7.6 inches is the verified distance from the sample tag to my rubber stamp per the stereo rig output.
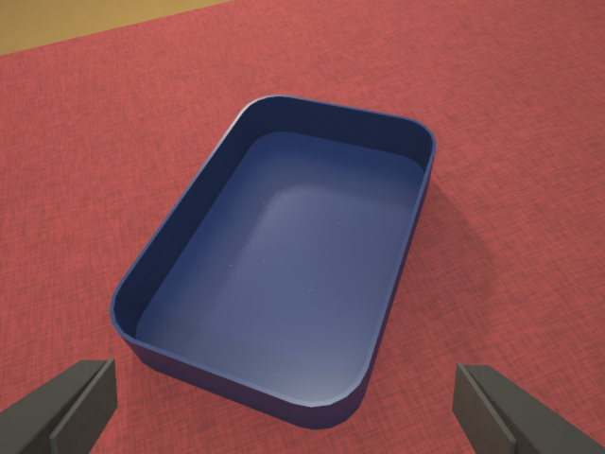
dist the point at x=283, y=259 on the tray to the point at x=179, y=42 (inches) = 12.2
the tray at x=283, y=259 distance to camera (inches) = 12.6
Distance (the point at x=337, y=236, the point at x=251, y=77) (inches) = 8.3
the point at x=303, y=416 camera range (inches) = 9.4
